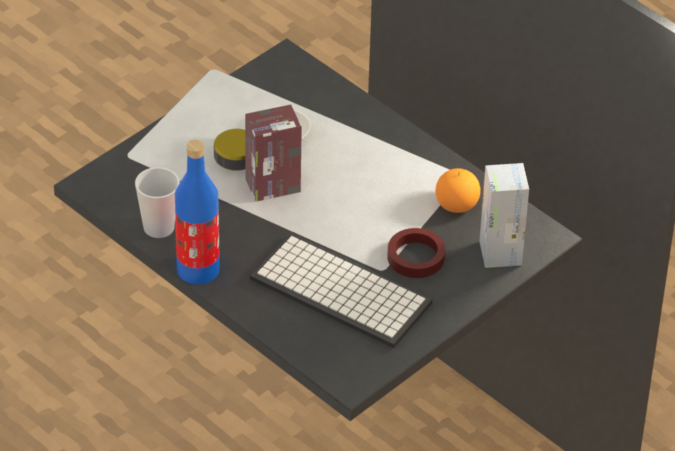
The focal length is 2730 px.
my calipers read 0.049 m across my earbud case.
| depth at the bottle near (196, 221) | 4.74 m |
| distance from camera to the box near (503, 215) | 4.8 m |
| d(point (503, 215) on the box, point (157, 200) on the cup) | 0.62 m |
